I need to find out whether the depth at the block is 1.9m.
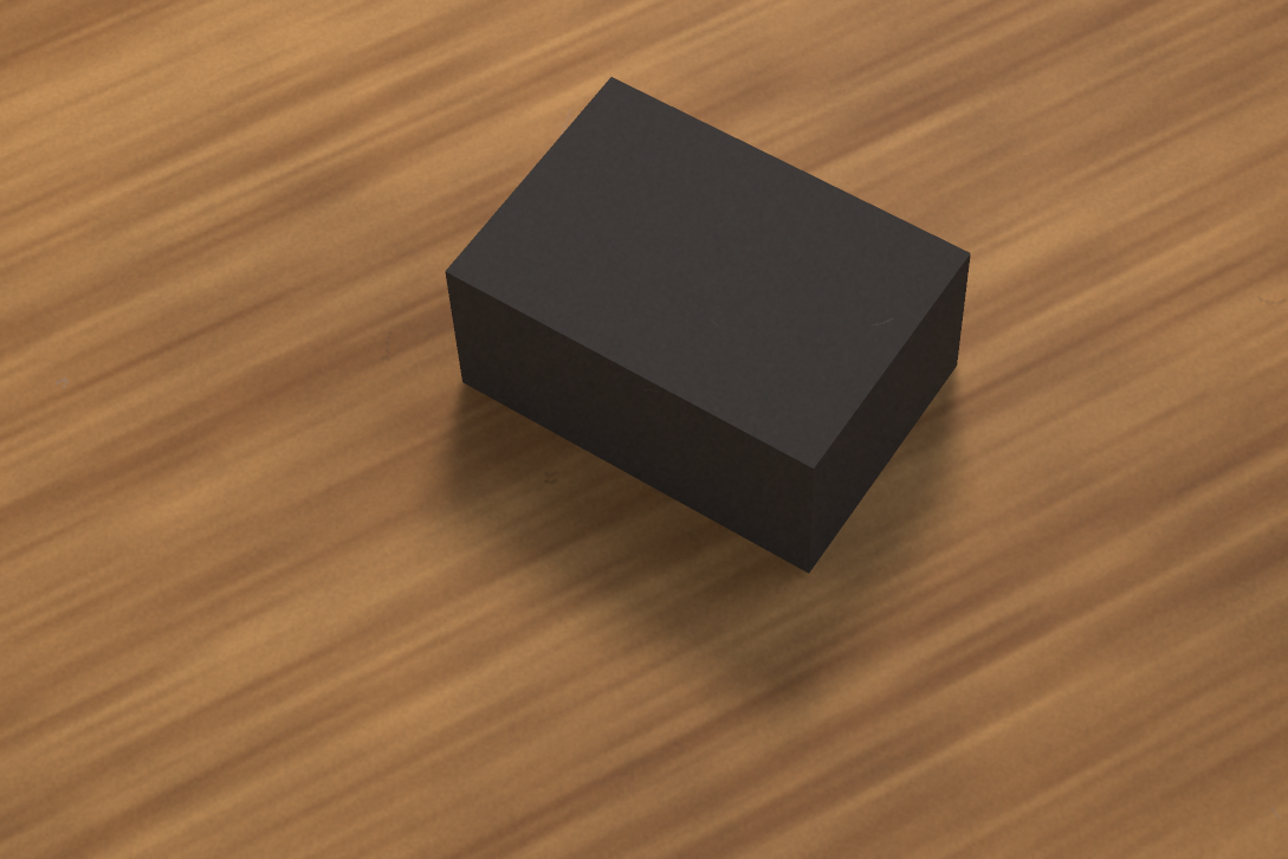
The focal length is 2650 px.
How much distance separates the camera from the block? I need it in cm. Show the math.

True size ≈ 7.1 cm
Edges: (505, 201), (913, 426)
Size in pixels = sqrt((913 - 505)^2 + (426 - 201)^2) = 466 px
Depth = focal length * true size / size in pixels = 2650 * 7.1 / 466 = 40.4 cm
